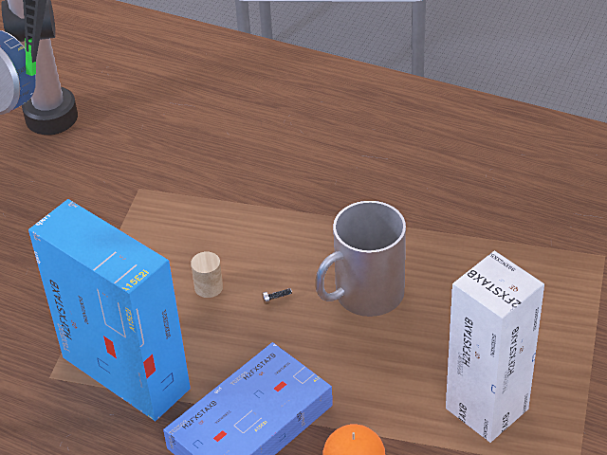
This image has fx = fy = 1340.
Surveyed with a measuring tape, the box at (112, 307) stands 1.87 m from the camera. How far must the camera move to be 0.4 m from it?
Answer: 1.47 m
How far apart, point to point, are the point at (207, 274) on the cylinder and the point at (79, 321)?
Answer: 0.25 m
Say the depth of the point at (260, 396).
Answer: 1.98 m
